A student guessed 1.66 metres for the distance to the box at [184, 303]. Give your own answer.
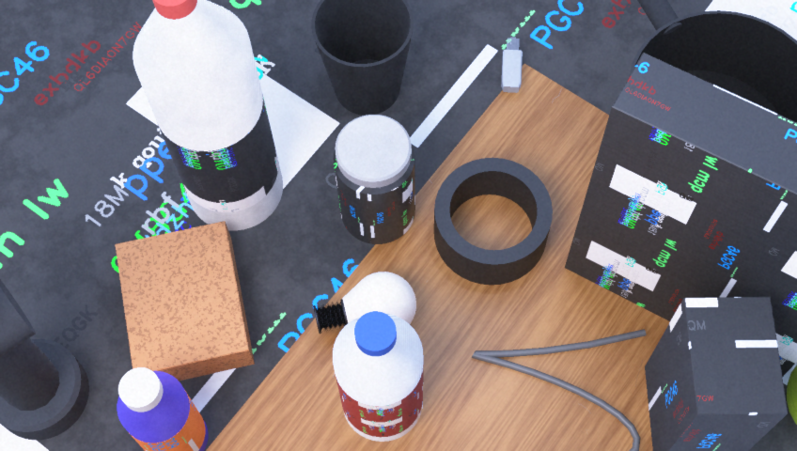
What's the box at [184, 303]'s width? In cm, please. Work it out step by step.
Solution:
Depth ~ 100.8 cm
Opposite edges: (125, 315), (241, 293)
Apparent span = sqrt((241 - 125)**2 + (315 - 293)**2) = 118 px
Focal length ~ 1180 px
Real span = depth * apparent span / focal length = 100.8 * 118 / 1180 = 10.1 cm
